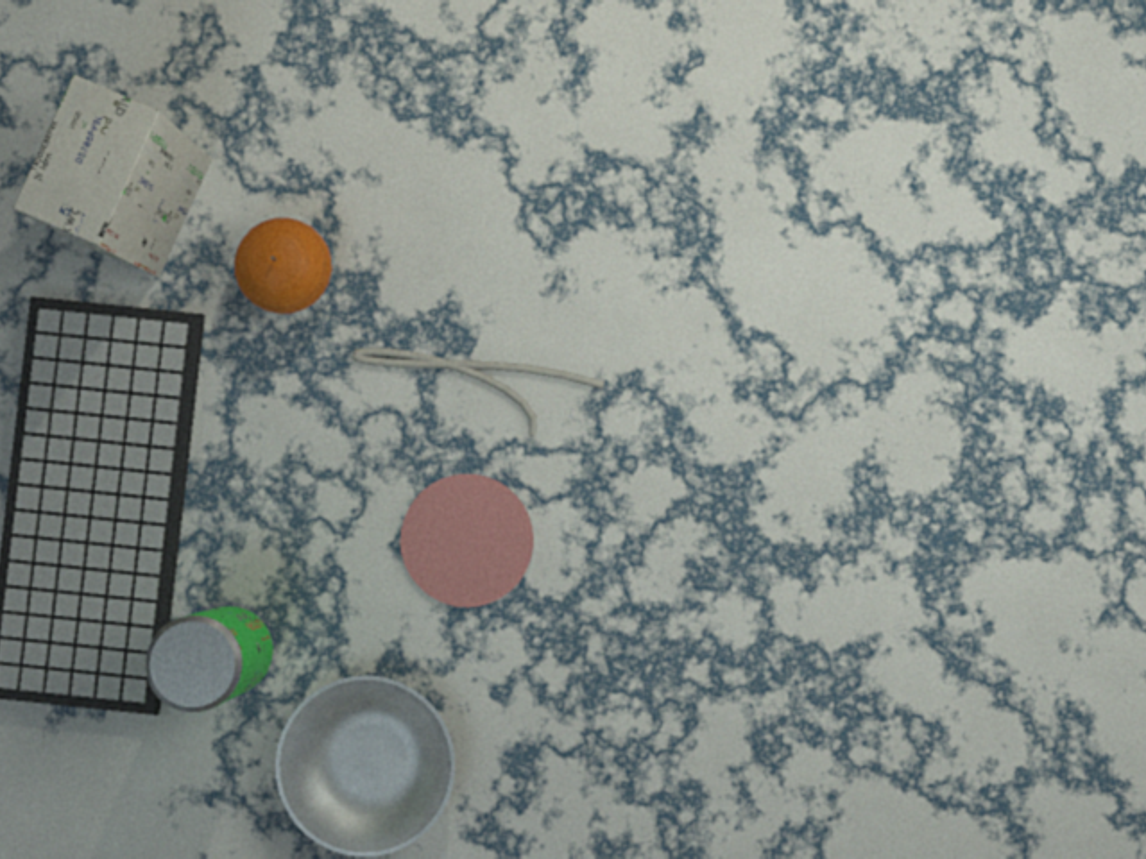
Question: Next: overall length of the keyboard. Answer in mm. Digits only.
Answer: 299

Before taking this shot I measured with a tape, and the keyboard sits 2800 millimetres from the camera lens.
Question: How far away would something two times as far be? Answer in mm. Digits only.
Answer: 5600

